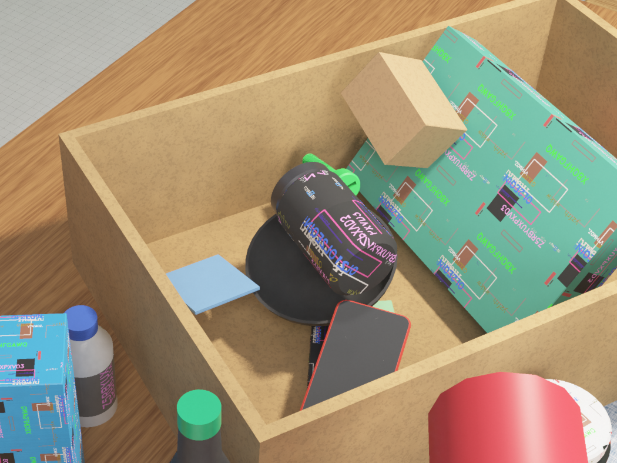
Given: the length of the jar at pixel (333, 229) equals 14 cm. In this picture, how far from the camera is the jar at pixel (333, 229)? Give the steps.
Real span ≈ 14.0 cm (from the question)
Endpoints: (289, 171), (378, 283)
Span in the image = √((378 - 289)² + (283 - 171)²) = 143 px
Focal length ≈ 1150 px
Distance = focal length × real span / span in the image = 1150 × 14.0 / 143 = 112.6 cm
